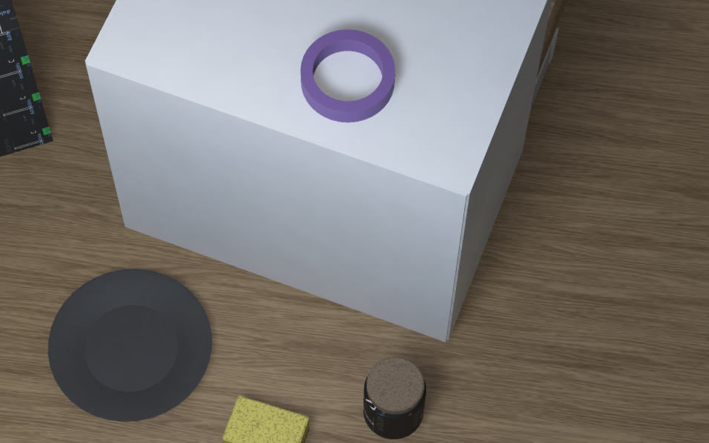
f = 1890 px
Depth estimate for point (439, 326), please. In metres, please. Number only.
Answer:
2.35
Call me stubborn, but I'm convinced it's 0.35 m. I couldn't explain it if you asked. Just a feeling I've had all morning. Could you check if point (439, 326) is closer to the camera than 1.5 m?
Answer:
No.
